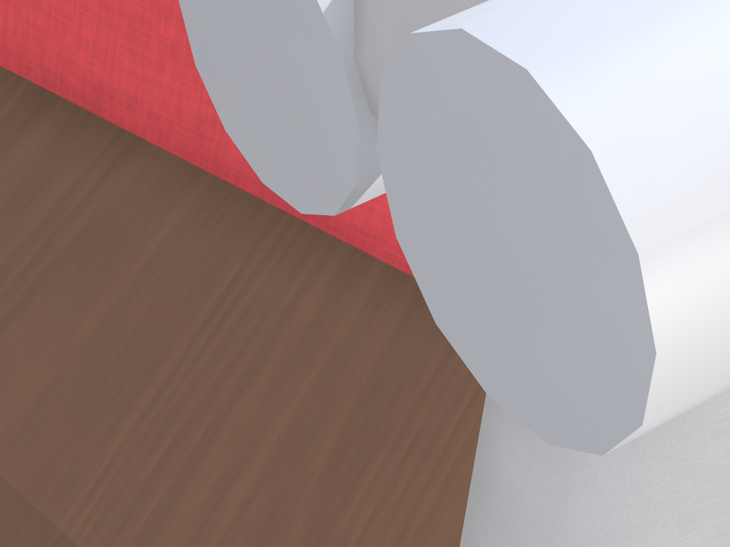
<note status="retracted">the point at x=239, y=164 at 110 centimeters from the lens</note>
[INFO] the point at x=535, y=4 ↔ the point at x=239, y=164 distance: 61 centimeters
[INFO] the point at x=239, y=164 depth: 108 centimeters
